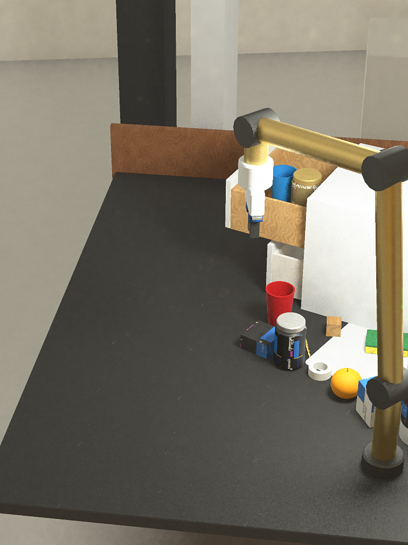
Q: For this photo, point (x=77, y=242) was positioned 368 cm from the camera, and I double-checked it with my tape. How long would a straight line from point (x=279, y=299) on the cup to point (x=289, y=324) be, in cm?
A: 11
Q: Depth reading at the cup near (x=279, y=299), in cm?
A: 230
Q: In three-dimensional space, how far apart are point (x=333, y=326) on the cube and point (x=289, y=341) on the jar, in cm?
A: 15
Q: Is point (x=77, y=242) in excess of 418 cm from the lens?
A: no
